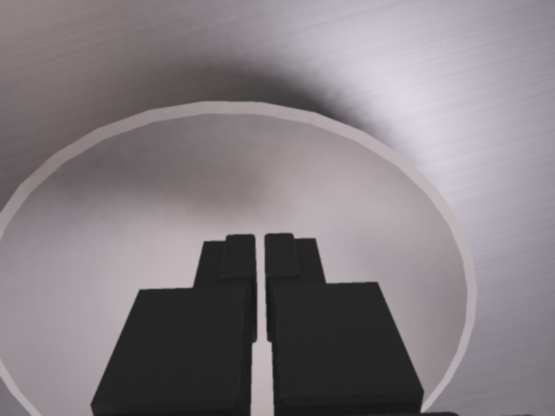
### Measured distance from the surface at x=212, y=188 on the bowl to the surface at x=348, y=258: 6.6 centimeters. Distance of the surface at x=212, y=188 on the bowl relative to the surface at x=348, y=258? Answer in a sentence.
You said it's 6.6 centimeters.

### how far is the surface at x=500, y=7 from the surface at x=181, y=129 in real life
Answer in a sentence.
It comes to 11.7 centimeters.

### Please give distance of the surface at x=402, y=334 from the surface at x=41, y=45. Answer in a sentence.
It comes to 17.9 centimeters.

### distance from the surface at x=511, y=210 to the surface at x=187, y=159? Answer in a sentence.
It comes to 13.8 centimeters.

